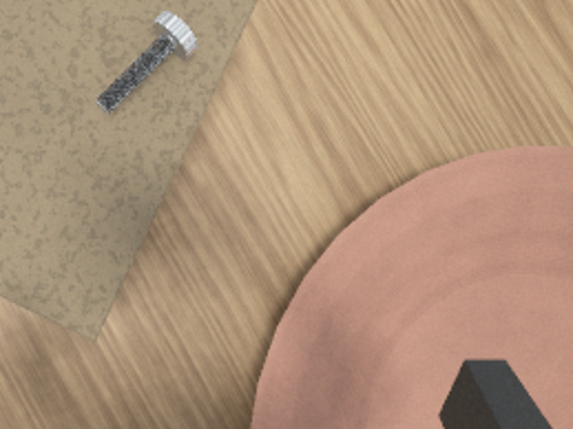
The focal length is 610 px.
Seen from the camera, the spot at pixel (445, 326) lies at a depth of 0.29 m.
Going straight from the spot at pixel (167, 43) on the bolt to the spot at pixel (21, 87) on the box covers 0.04 m.
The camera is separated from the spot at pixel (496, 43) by 0.31 m.
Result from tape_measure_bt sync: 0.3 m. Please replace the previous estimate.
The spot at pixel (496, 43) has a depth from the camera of 0.3 m.
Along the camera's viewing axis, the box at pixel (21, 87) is 0.15 m out.
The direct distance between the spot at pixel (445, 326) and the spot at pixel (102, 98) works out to 0.19 m.
